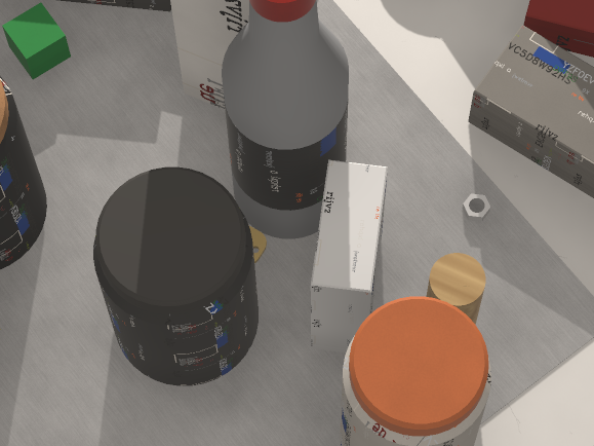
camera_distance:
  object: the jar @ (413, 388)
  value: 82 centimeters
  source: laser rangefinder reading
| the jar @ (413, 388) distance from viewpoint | 82 centimeters |
